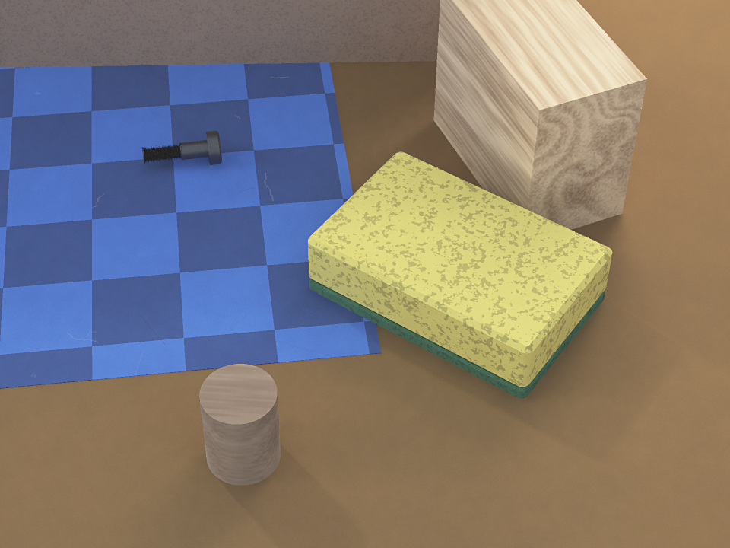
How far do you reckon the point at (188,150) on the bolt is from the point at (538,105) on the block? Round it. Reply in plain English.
Somewhere around 17 cm.
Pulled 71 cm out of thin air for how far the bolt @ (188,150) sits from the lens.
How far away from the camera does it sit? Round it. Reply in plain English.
66 cm.
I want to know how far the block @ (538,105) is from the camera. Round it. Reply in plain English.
It's 58 cm away.
